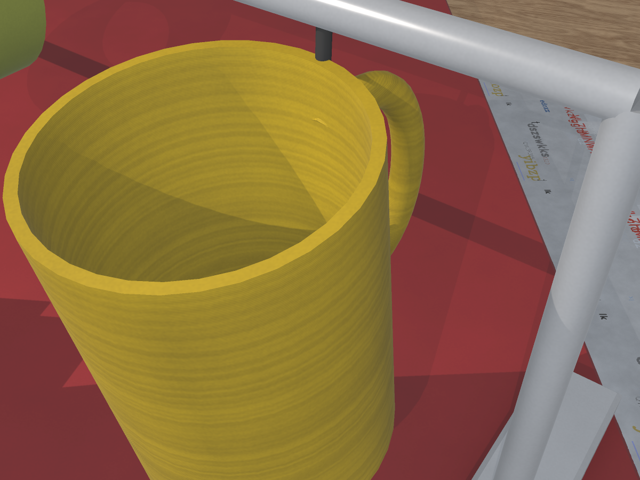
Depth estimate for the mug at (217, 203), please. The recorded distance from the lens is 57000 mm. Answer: About 220 mm, going by the photo. Is 57000 mm a typo?
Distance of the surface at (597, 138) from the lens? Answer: It's 145 mm away.
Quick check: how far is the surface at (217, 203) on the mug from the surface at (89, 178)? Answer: I get 43 mm.
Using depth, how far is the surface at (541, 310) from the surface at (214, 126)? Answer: The distance is about 190 mm.
